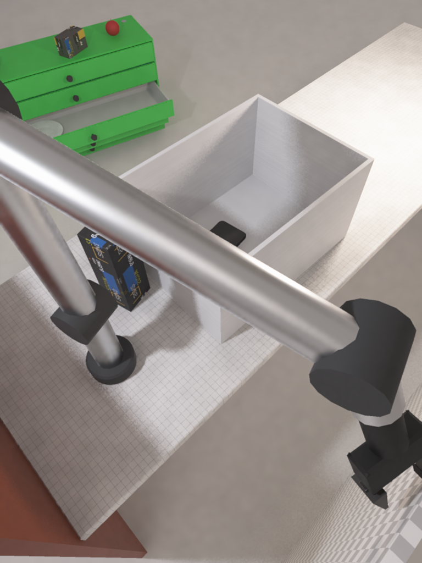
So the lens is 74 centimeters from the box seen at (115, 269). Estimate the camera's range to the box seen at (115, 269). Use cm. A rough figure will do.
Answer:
74 centimeters.
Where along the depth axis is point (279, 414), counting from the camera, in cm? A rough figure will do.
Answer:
About 138 centimeters.
